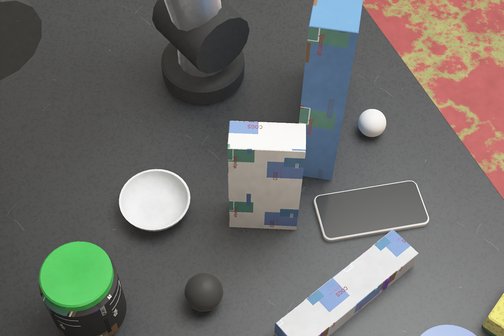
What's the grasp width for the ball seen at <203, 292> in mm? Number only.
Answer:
46
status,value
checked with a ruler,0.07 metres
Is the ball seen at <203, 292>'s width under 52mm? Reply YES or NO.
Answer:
NO
